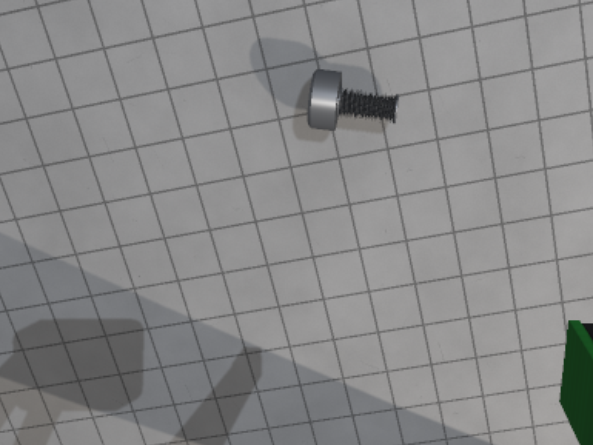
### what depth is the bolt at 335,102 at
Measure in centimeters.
32.9 cm

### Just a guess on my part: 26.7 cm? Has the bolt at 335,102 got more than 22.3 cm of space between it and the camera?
yes

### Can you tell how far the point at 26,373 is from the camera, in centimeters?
44.7 cm

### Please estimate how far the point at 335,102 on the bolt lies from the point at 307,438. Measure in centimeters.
22.4 cm

